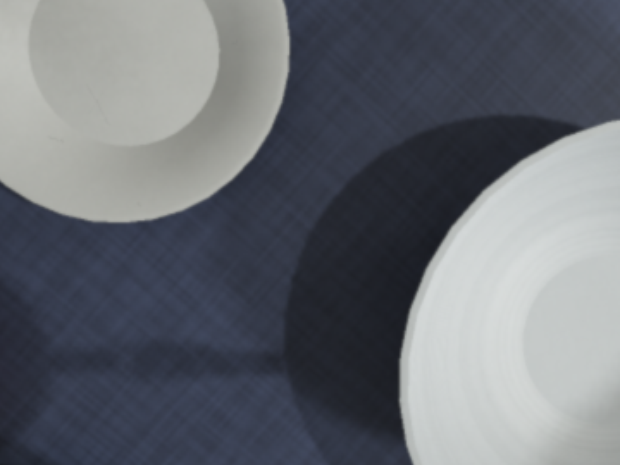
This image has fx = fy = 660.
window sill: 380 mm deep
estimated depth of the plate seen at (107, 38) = 287 mm.
